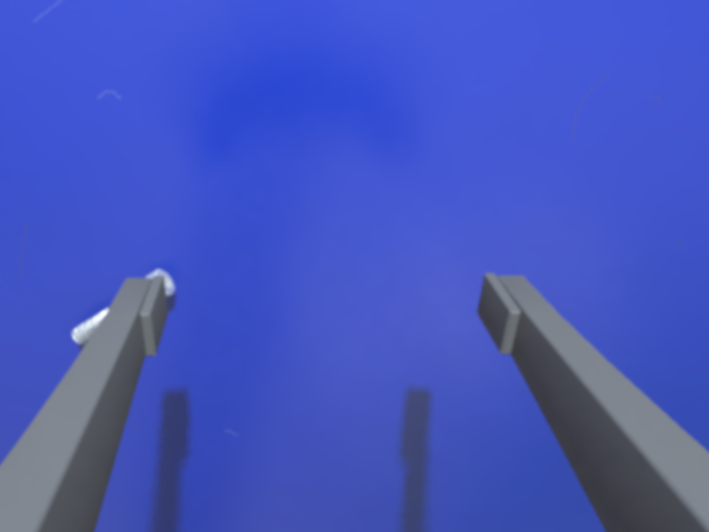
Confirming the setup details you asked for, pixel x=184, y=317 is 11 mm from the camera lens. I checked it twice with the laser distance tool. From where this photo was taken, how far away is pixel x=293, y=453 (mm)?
216 mm.
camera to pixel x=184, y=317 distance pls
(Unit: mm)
It looks closer to 181 mm, so I'd double-check that 11 mm.
